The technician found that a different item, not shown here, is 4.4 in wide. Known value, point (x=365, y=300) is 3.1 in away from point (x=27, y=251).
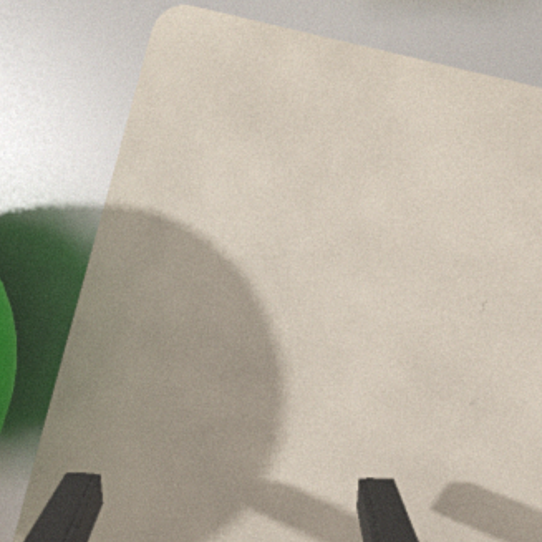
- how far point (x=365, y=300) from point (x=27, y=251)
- According to the information above, 3.1 in.
